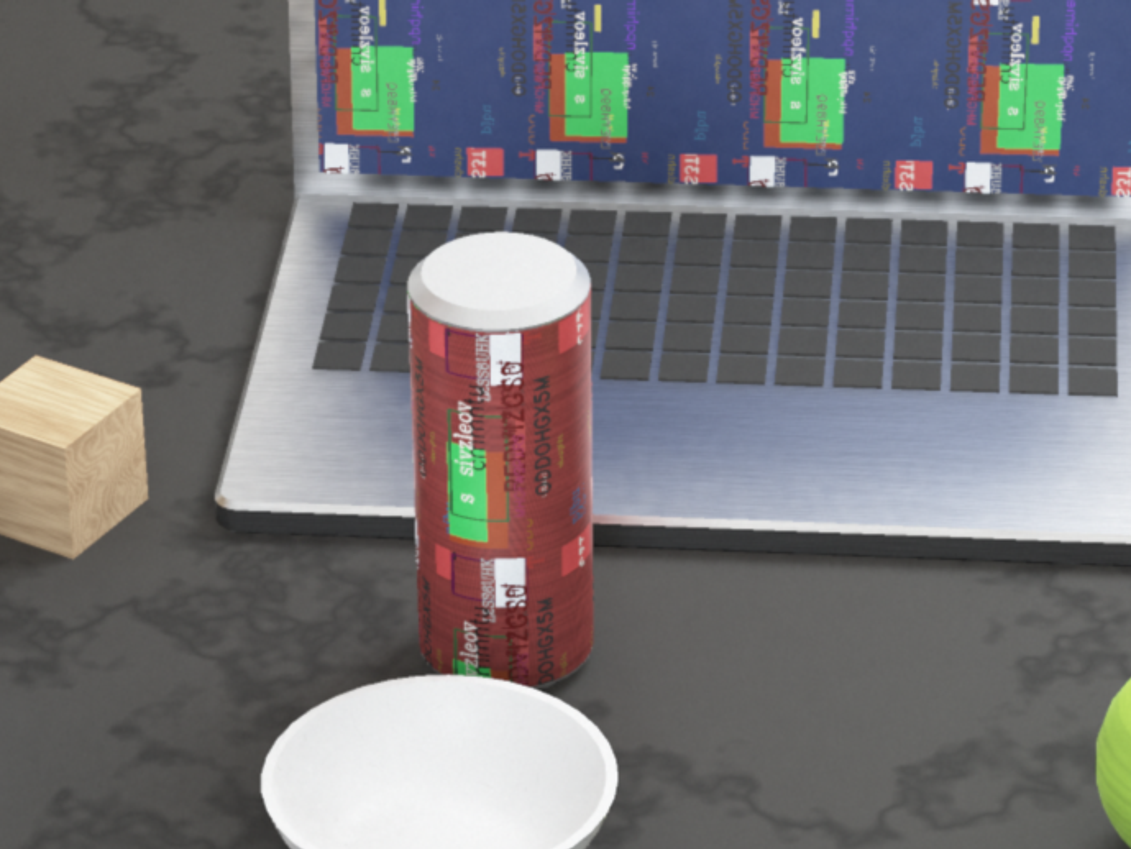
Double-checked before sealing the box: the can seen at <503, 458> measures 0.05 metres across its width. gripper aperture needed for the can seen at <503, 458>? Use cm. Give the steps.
True size = 5.0 cm, as given
There's nothing to calculate: the width is 5.0 cm.
